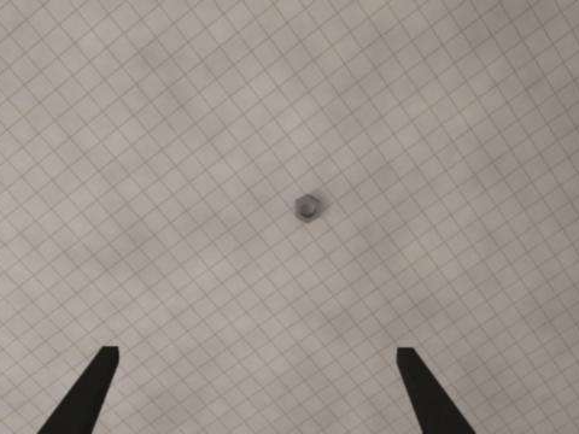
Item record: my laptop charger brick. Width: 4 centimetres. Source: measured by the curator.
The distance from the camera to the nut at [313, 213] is 43.3 centimetres.
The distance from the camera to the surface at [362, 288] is 45.7 centimetres.
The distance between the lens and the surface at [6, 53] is 39.4 centimetres.
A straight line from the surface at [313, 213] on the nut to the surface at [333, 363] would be 11.6 centimetres long.
